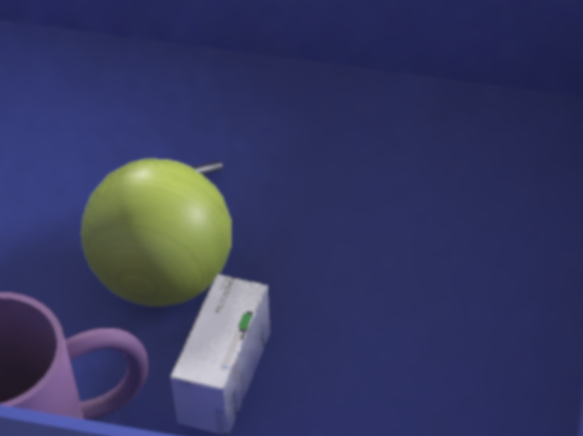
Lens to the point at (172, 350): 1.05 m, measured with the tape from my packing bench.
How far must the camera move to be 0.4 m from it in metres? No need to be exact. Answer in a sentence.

That would be 0.65 m.

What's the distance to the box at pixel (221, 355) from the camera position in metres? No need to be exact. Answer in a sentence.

The camera sees the box at pixel (221, 355) at a depth of 0.98 m.

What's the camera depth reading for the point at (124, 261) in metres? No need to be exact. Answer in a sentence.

The point at (124, 261) is at a depth of 1.01 m.

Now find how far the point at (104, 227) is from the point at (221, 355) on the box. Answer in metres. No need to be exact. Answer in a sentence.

From the point at (221, 355) on the box to the point at (104, 227) it is 0.13 m.

